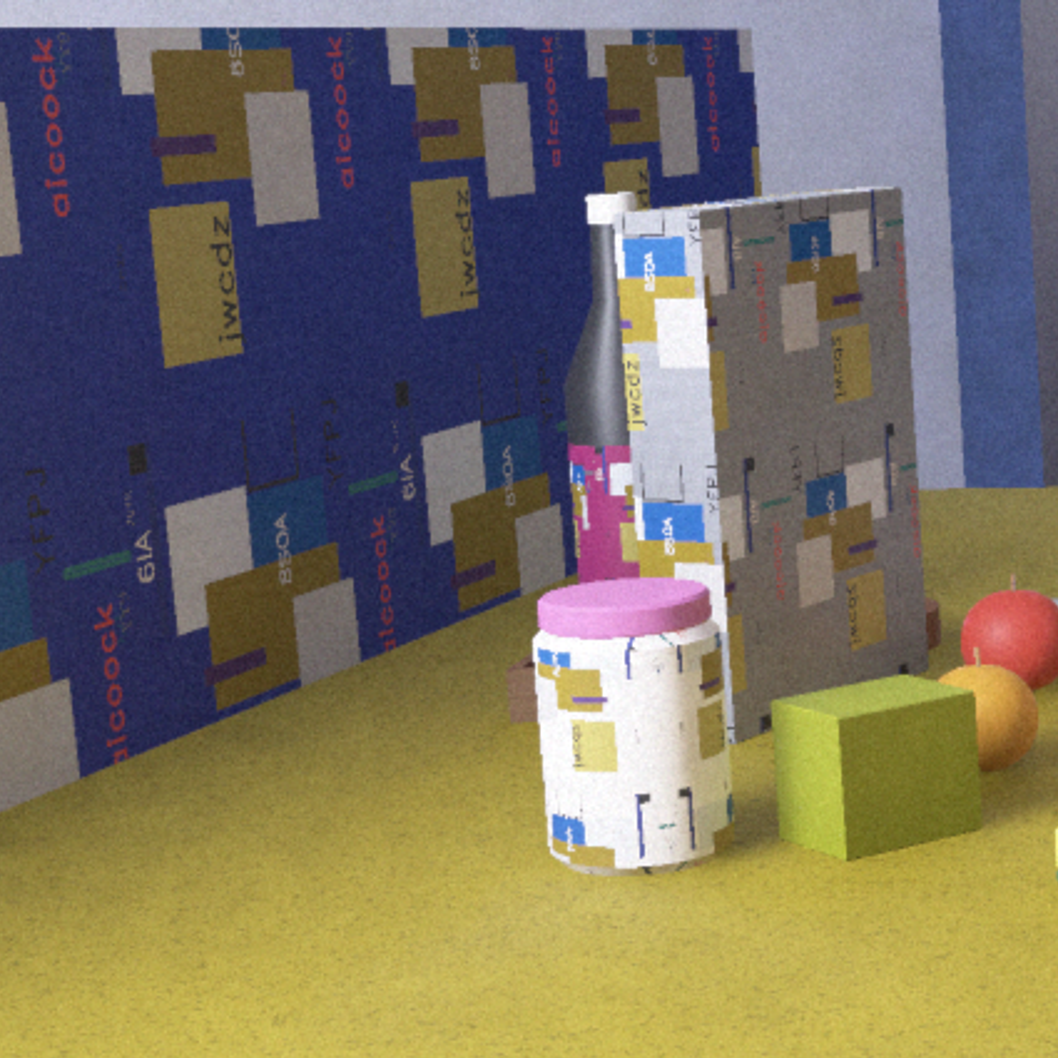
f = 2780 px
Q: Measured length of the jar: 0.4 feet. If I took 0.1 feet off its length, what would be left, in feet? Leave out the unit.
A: 0.3
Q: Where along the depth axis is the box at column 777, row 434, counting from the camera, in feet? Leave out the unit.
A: 4.5
